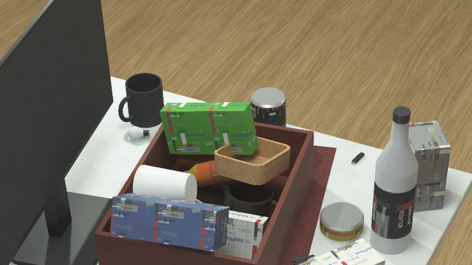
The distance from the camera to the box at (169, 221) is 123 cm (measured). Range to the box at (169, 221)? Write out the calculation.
Distance from the camera ≈ 123.0 cm (your figure)
No estimate is needed, so the answer is 123.0 cm.
